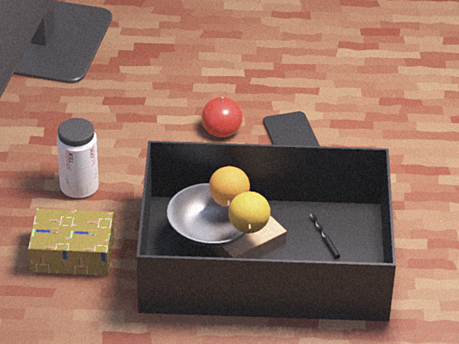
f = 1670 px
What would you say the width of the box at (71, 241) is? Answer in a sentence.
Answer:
Width-wise, the box at (71, 241) comes in at 0.13 m.
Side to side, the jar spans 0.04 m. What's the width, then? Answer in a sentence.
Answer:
The jar has a width of 0.04 m.
